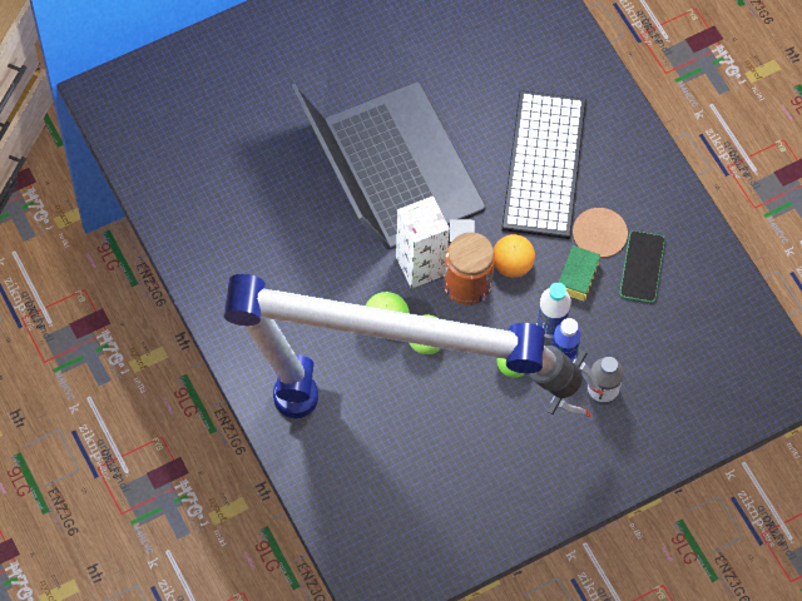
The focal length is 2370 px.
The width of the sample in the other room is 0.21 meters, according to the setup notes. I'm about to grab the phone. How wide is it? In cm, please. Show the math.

Distance ≈ 444.7 cm
Edges: (624, 264), (660, 270)
Size in pixels = √((660 - 624)² + (270 - 264)²) = 36 px
True size = distance · size in pixels / focal length = 444.7 · 36 / 2370 = 6.8 cm
